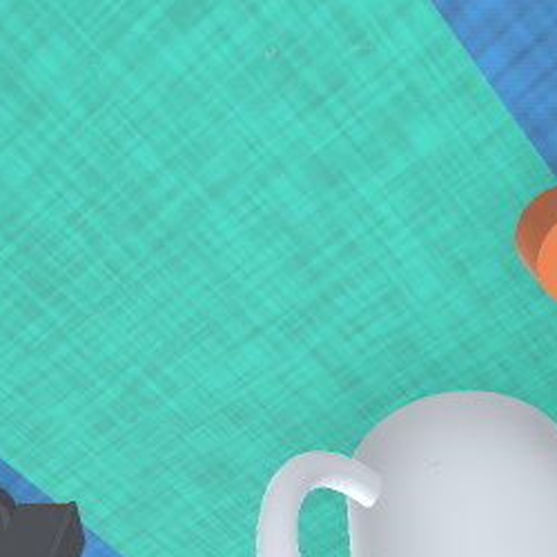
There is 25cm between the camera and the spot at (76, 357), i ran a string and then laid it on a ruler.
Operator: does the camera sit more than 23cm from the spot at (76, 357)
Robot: yes
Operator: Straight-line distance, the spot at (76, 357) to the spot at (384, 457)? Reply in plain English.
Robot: The Euclidean distance from the spot at (76, 357) to the spot at (384, 457) measures 13cm.
